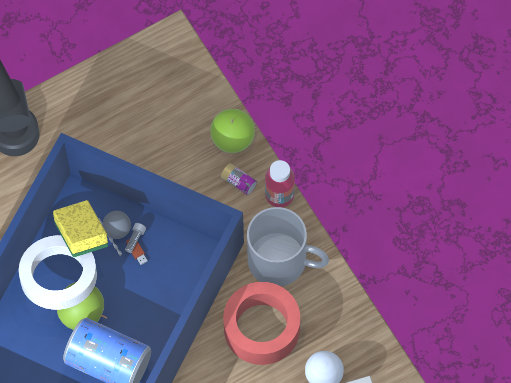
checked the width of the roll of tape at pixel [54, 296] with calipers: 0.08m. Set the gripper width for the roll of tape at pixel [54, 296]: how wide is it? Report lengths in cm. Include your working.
Real span ≈ 8.0 cm (your figure)
So the width is 8.0 cm.
